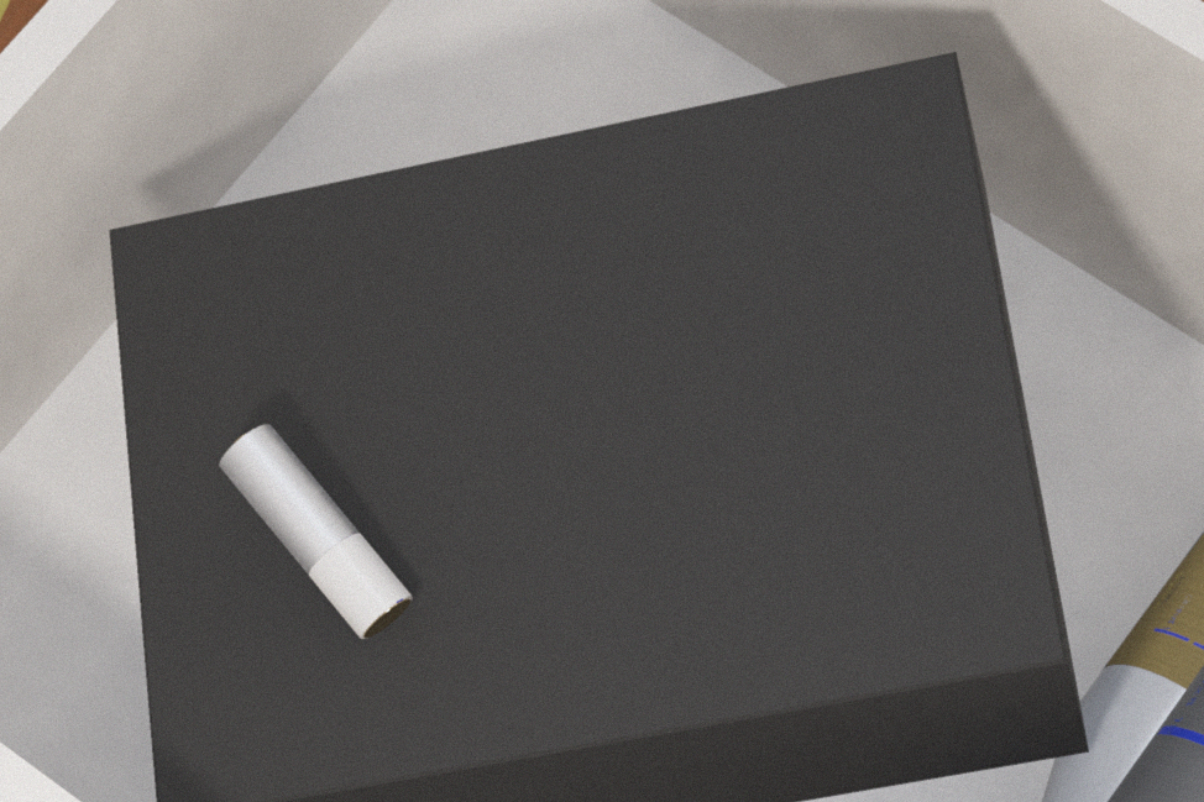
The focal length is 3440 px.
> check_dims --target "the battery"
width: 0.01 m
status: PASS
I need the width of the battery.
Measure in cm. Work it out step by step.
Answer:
Physical size: about 1.0 cm (your figure)
No estimate is needed, so the answer is 1.0 cm.
